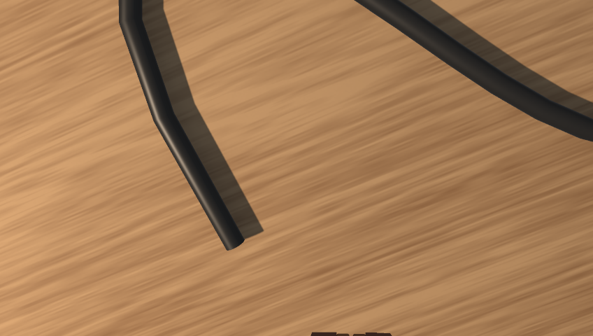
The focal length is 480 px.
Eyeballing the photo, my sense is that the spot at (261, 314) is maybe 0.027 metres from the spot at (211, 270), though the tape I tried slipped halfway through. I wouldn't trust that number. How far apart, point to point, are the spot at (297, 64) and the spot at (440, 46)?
0.042 metres

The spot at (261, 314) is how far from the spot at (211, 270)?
0.023 metres

